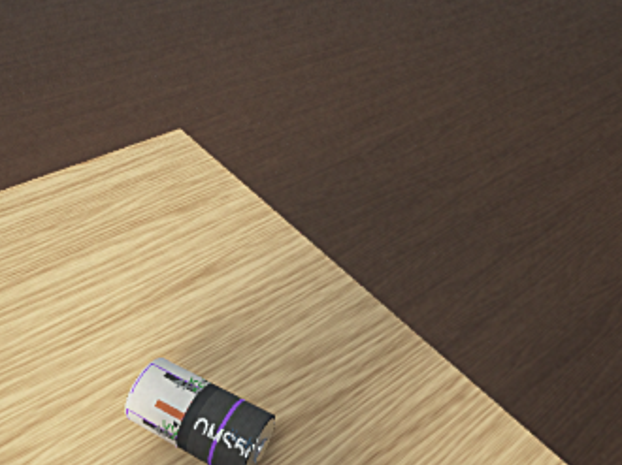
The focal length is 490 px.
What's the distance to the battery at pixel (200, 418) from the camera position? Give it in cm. Estimated at 16 cm.
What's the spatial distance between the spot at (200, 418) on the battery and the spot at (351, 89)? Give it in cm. About 191 cm apart.
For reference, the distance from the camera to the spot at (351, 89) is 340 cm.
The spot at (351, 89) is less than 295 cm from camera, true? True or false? false
